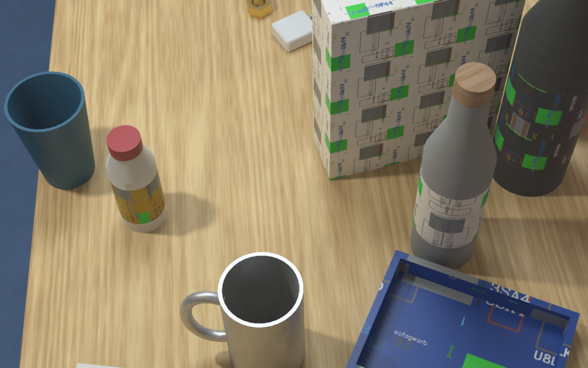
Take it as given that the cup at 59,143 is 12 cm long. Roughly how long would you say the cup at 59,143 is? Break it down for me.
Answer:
Real size: about 12.0 cm, as given
So the length is 12.0 cm.
